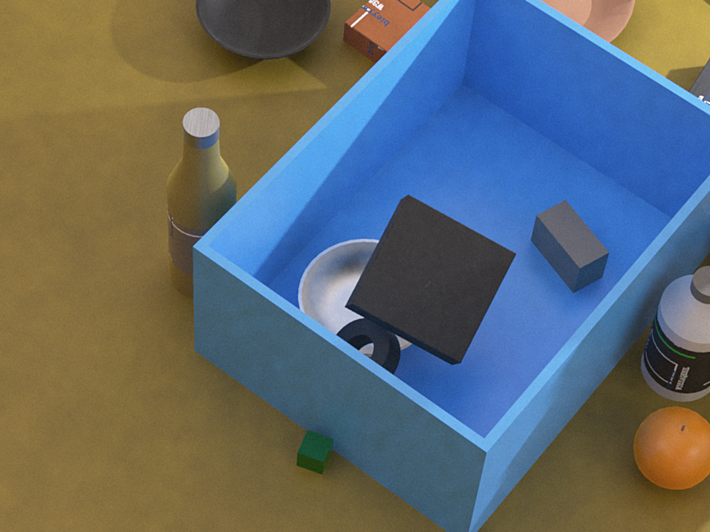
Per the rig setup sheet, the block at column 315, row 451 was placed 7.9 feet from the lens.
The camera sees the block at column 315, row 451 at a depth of 7.9 feet.
